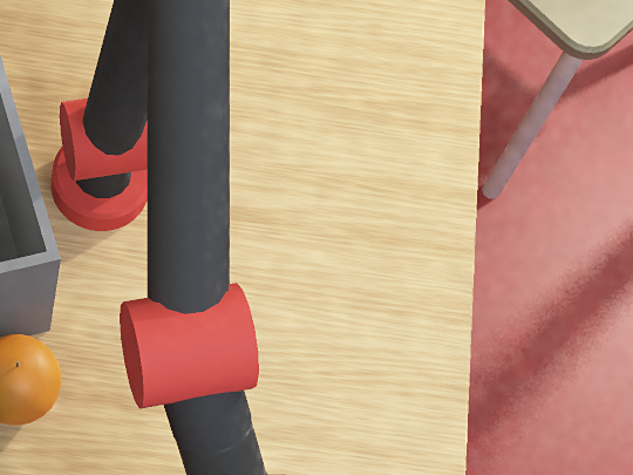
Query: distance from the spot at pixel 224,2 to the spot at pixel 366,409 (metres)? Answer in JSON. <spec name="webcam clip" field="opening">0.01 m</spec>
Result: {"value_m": 0.64}
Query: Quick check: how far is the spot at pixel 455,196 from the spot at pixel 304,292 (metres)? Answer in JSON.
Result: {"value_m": 0.19}
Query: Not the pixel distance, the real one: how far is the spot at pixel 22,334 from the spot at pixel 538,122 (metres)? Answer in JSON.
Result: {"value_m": 1.13}
